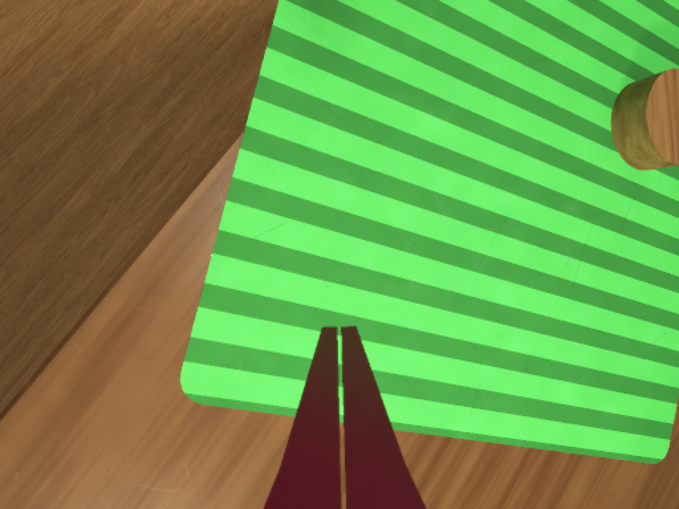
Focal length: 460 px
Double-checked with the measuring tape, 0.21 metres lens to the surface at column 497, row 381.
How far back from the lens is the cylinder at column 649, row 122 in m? 0.215 m
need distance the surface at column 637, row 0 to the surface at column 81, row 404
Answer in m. 0.31 m
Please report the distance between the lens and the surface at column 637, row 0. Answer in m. 0.236 m
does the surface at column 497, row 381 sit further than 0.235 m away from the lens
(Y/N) N
